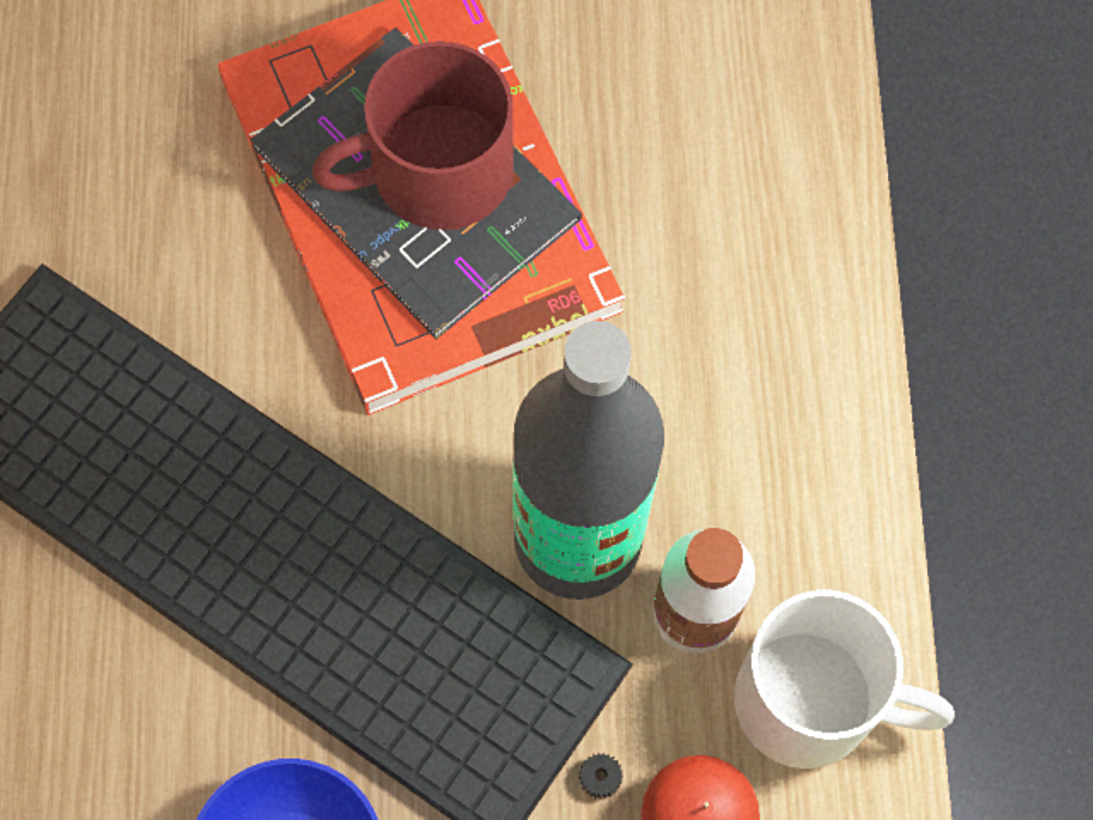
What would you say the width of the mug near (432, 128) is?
0.093 meters

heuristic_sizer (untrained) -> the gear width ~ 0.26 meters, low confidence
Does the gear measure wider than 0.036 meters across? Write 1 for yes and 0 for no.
0

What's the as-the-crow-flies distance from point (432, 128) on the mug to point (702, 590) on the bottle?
0.35 meters

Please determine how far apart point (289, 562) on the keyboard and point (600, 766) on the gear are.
0.213 meters

